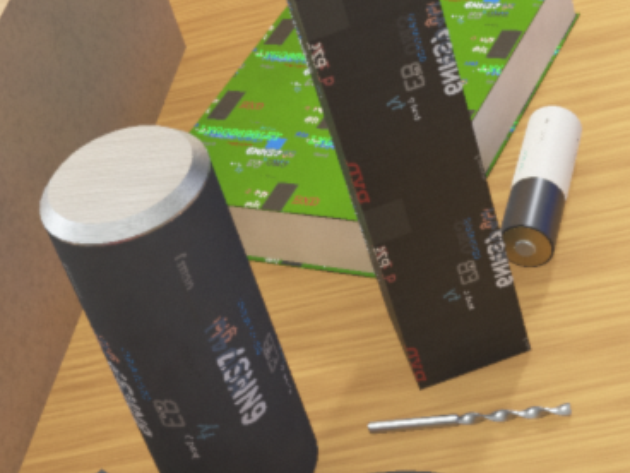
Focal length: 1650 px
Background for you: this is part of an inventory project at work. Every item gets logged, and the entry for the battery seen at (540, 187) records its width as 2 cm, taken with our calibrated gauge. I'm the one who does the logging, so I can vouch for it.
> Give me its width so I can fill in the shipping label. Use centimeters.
2 cm wide.
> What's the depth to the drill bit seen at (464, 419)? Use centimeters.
The depth is 54.9 cm.
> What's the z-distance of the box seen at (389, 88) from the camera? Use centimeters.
It's 50.1 cm away.
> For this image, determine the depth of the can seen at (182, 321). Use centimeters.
48.7 cm from the camera.
